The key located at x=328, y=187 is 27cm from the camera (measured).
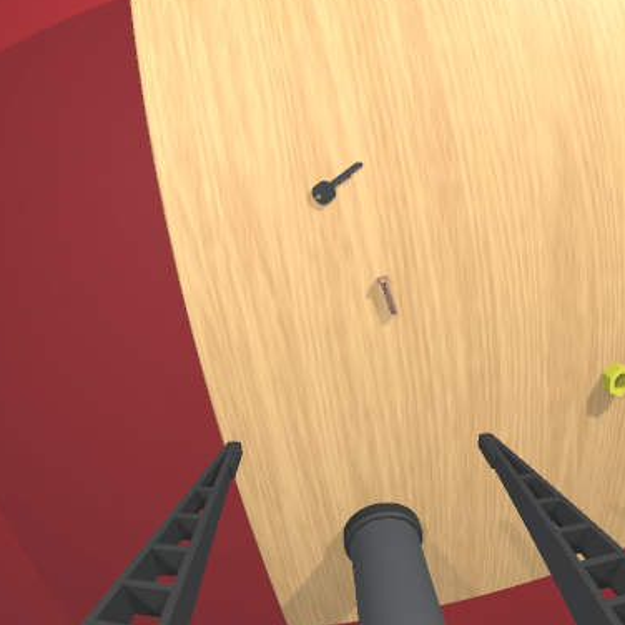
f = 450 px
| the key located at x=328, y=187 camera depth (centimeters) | 27 |
